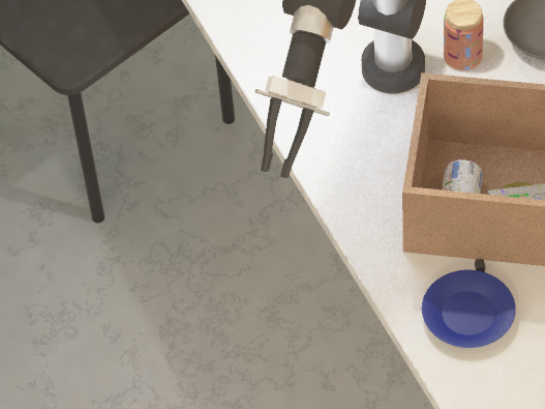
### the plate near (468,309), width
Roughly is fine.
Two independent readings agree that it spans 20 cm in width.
20 cm

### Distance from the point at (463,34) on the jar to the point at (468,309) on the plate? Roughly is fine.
It comes to 68 cm.

